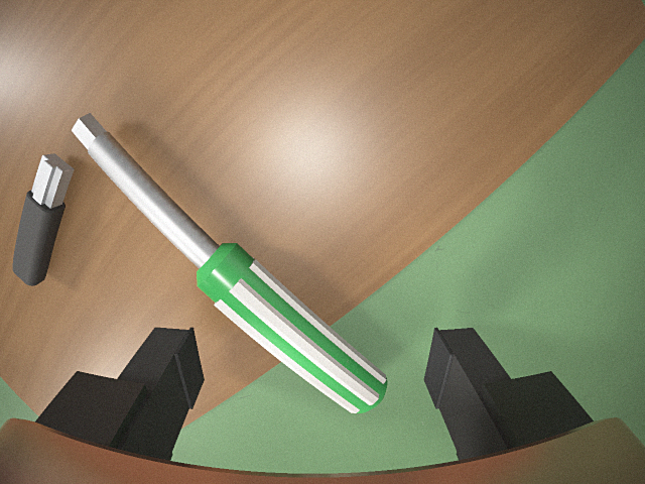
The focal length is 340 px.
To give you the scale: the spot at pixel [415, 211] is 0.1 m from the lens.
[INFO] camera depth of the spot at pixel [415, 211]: 0.1 m
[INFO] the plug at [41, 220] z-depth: 0.09 m
